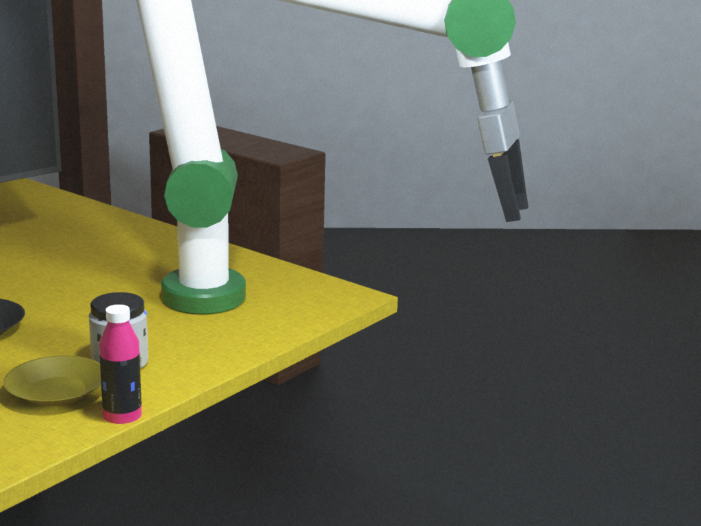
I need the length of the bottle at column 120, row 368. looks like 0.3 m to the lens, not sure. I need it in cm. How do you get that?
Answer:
Depth ≈ 150.5 cm
Opposite edges: (117, 304), (122, 423)
Span in the image = √((122 - 117)² + (423 - 304)²) = 119 px
Focal length ≈ 1150 px
Physical span = depth × span in the image / focal length = 150.5 × 119 / 1150 = 15.6 cm
